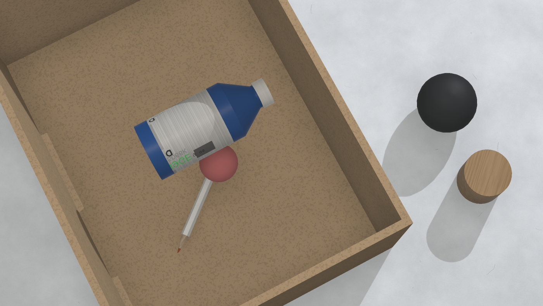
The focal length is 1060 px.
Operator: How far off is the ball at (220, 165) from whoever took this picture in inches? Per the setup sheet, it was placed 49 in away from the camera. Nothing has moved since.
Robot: 49 in.
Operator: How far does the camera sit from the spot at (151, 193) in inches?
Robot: Approx. 50.9 in.
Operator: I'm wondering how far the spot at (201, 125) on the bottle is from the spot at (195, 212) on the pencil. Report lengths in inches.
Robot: Approx. 5.1 in.
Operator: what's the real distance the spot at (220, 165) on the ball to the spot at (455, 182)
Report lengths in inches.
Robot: Approx. 11.5 in.
